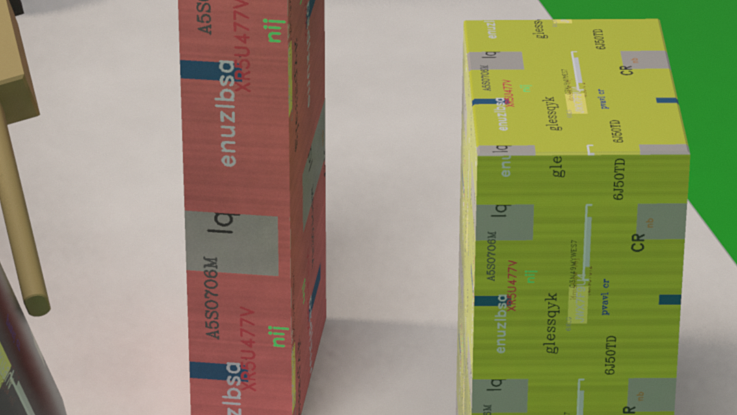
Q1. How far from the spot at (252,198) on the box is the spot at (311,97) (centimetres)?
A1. About 5.6 centimetres.

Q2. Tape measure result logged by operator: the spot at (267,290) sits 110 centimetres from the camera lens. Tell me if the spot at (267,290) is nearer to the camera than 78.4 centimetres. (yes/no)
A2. no

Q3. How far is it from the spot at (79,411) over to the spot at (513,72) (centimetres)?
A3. Straight line: 23.9 centimetres.

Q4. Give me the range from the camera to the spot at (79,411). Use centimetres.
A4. Depth: 115.4 centimetres.

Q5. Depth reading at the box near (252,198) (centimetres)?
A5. Depth: 108.2 centimetres.

